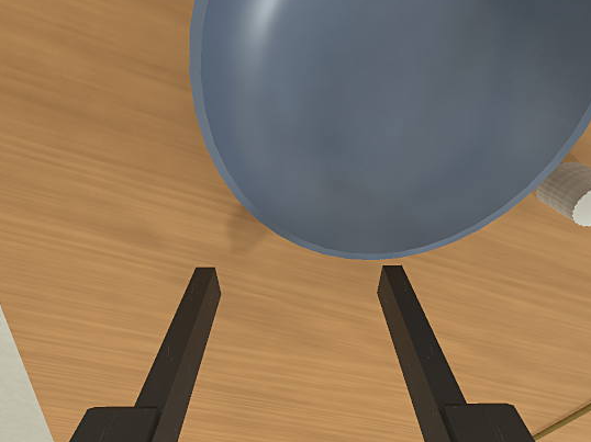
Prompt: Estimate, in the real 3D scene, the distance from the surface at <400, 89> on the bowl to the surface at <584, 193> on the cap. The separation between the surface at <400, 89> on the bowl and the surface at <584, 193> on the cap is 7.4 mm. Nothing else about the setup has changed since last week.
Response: That 7.4 mm doesn't fit this picture. I'd estimate 7.4 centimetres.

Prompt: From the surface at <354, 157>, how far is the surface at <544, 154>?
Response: 5.9 centimetres.

